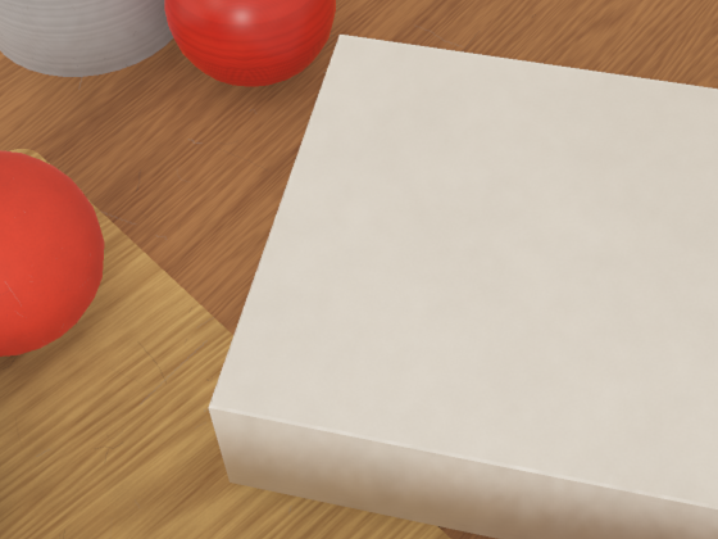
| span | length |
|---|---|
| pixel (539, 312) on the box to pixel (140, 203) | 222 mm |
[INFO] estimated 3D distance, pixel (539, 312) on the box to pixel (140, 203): 222 mm.
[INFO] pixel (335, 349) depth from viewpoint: 409 mm.
